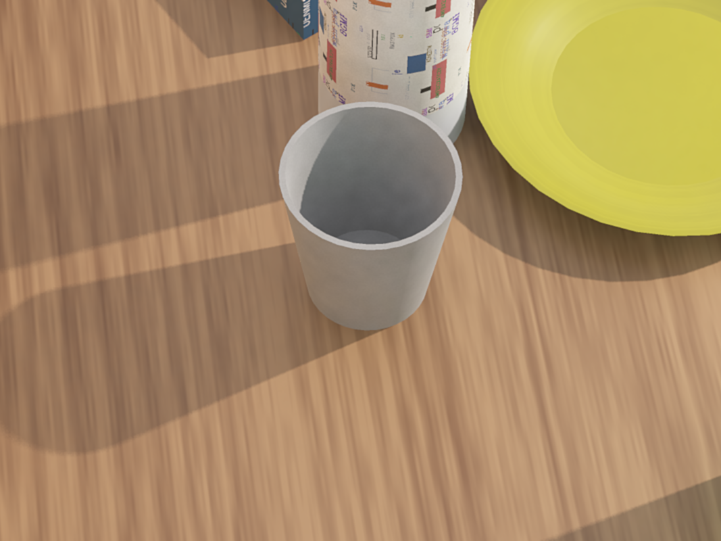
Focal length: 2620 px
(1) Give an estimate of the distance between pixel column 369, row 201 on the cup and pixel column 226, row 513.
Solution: 0.18 metres
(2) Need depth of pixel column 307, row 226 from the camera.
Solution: 1.2 metres
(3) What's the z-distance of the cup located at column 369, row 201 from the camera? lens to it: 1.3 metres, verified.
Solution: 1.3 metres
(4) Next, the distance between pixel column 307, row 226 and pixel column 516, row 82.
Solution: 0.2 metres
